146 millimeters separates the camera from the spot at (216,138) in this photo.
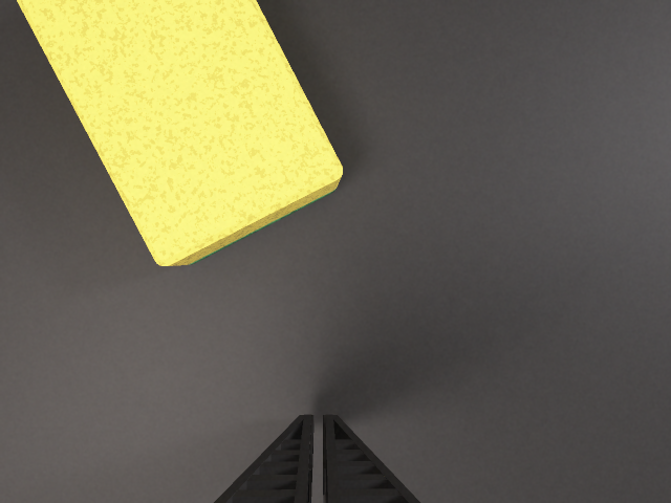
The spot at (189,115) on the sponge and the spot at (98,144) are 32 millimeters apart.
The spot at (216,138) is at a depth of 146 millimeters.
